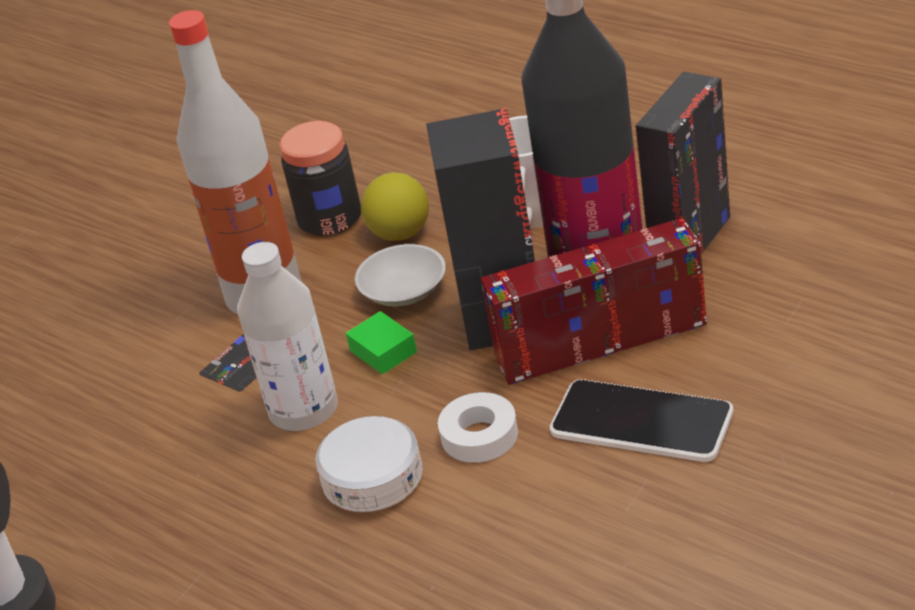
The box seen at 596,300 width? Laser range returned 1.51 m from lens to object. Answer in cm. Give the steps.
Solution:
Distance from the camera = 151.0 cm, as given
Endpoints: (582, 248), (613, 352)
Apparent size = √((613 - 582)² + (352 - 248)²) = 109 px
Focal length ≈ 1720 px
Real size = distance from the camera · apparent size / focal length = 151.0 · 109 / 1720 = 9.6 cm
